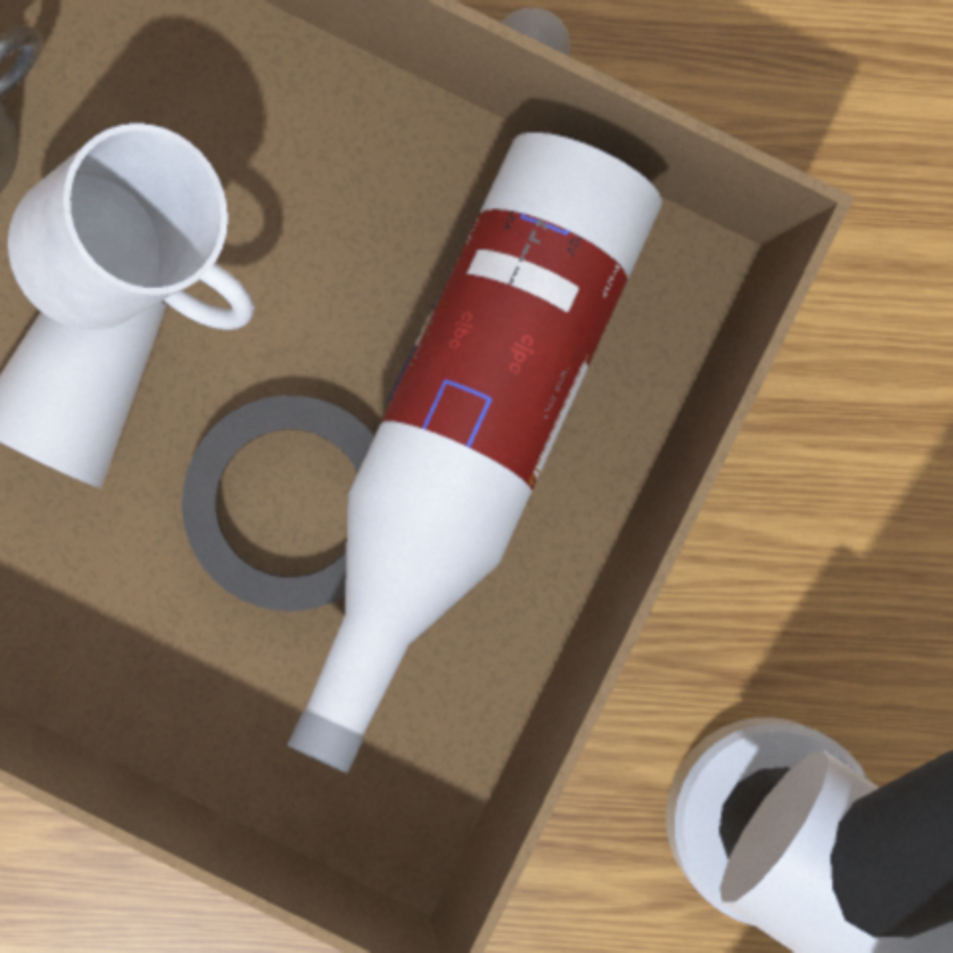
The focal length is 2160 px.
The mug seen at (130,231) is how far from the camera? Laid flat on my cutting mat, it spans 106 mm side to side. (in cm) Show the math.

Actual size = 10.6 cm, as given
Edges: (10, 226), (225, 226)
Size in pixels = 225 − 10 = 215 px
Distance = focal length × actual size ÷ size in pixels = 2160 × 10.6 ÷ 215 = 106.5 cm
